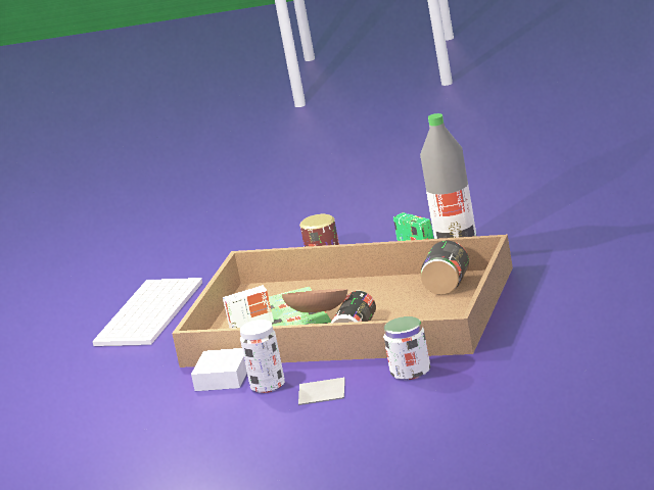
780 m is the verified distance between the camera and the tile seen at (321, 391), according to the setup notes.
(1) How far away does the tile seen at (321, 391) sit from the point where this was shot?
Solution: Roughly 4.49 m. The 780 m figure must have the wrong number or unit.
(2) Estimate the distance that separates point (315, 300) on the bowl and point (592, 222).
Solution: about 0.71 m
